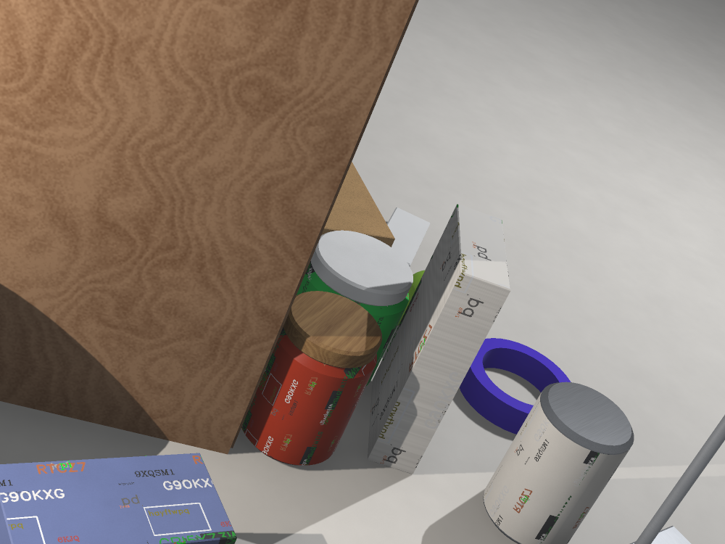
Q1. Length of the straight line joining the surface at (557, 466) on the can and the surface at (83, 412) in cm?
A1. They're about 33.4 centimeters apart.

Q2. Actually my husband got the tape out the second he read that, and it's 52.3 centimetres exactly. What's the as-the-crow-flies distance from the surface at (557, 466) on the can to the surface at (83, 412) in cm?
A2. I'll go with the given 52.3 centimeters.

